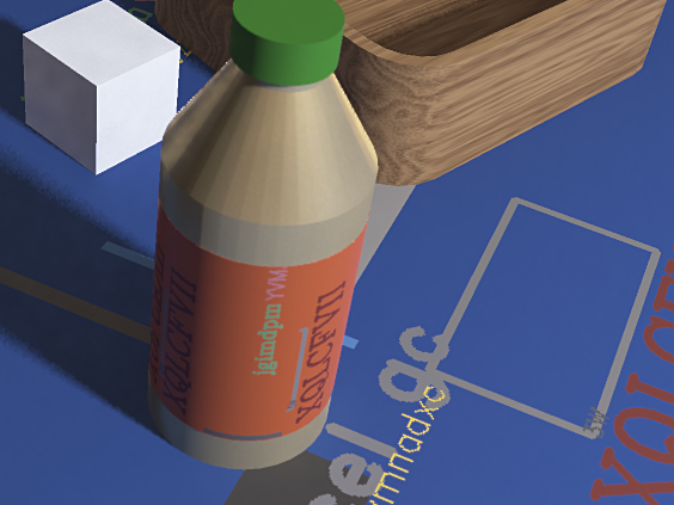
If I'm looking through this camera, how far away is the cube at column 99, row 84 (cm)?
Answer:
49.3 centimeters
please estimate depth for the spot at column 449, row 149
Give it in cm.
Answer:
54.5 centimeters
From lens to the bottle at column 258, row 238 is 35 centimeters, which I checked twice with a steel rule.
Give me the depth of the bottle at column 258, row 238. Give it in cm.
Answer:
35 centimeters
